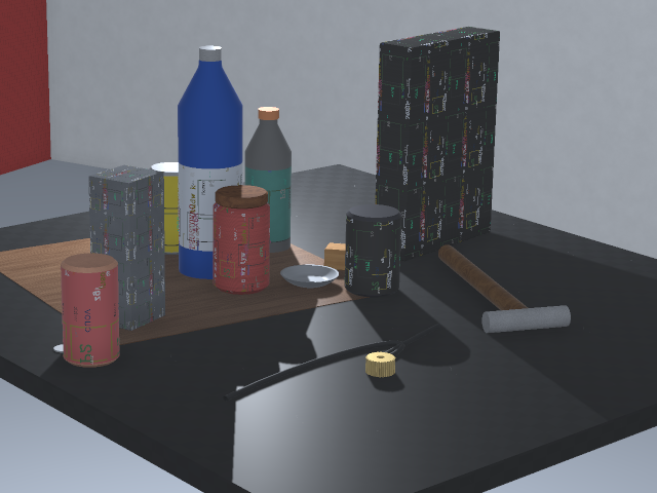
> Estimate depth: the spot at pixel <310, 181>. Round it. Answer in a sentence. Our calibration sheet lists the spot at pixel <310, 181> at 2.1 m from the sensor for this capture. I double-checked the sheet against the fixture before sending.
The depth of the spot at pixel <310, 181> is 2.1 m.
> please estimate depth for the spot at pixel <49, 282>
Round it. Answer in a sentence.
The camera sees the spot at pixel <49, 282> at a depth of 1.7 m.
